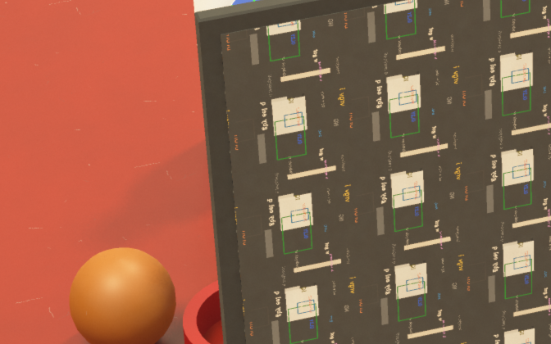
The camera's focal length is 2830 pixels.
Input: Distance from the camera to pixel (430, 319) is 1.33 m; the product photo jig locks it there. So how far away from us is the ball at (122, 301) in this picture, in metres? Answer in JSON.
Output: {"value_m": 1.74}
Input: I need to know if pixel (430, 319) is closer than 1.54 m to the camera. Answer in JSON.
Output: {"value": true}
